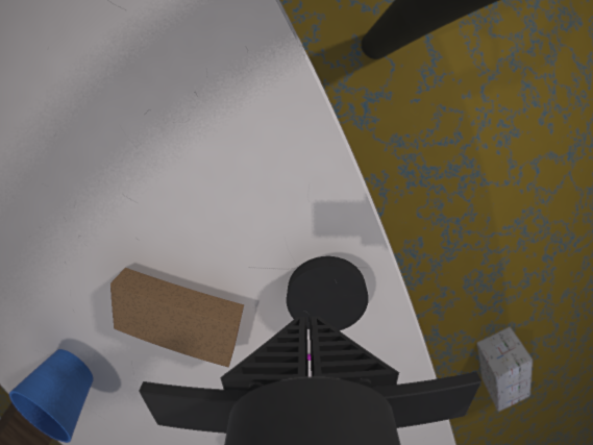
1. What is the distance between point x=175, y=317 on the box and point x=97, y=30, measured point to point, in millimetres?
Approximately 213 millimeters.
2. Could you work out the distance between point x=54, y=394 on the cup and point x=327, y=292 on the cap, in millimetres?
Approximately 294 millimeters.
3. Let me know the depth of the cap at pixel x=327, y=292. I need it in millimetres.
Approximately 214 millimeters.
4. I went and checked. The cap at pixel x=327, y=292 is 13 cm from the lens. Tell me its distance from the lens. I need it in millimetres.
130 millimeters.
